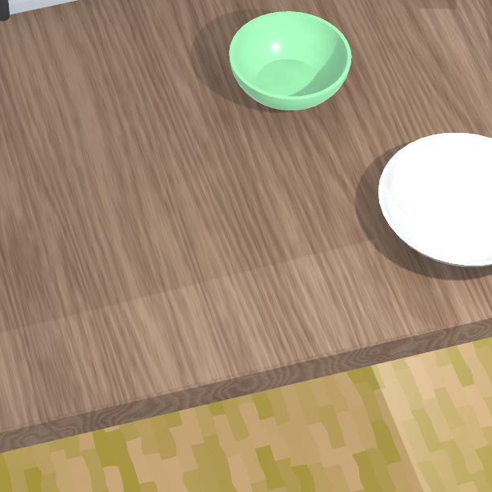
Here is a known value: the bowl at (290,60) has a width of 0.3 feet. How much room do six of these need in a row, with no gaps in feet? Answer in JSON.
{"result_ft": 1.8}
